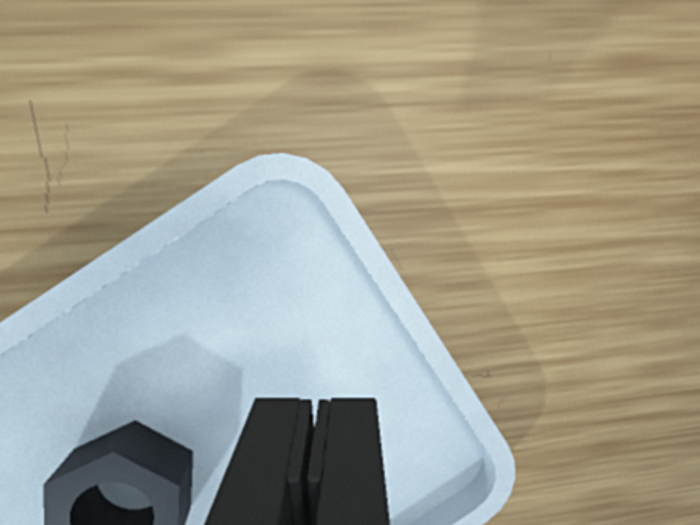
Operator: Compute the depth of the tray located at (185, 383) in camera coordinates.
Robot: roughly 137 millimetres
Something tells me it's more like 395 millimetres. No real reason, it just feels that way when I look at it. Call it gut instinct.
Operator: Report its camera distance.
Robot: roughly 137 millimetres
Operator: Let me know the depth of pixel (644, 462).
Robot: roughly 160 millimetres
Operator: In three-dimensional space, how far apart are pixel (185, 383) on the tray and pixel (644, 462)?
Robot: roughly 156 millimetres
